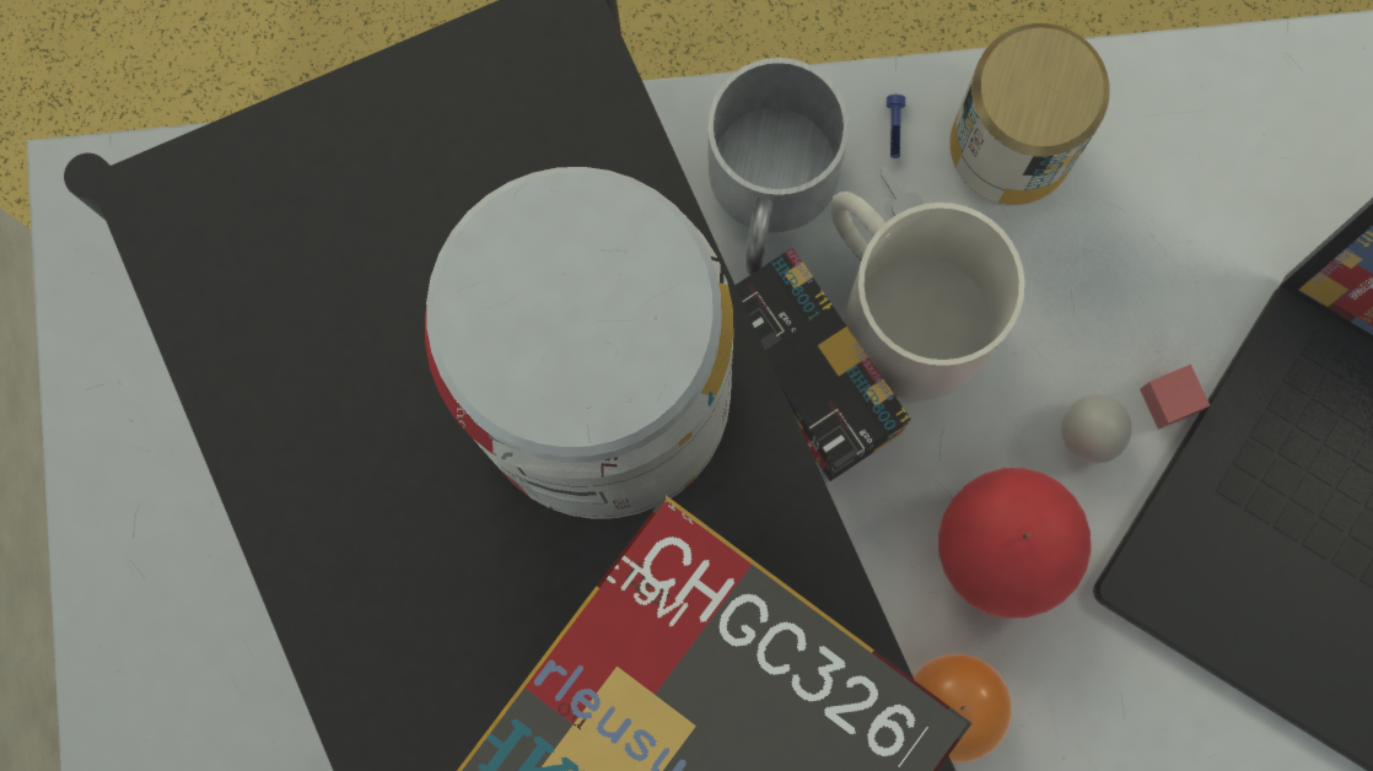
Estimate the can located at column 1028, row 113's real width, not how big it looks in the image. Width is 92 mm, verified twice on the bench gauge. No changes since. 92 mm
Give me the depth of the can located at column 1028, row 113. approximately 1347 mm
